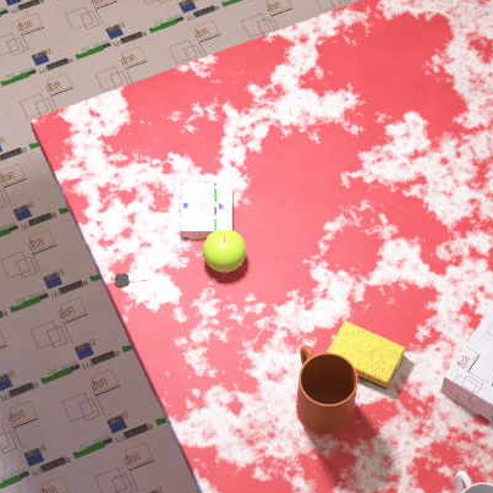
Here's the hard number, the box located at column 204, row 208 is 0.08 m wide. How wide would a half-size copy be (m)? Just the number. 0.04
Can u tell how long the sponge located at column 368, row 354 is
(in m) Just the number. 0.1
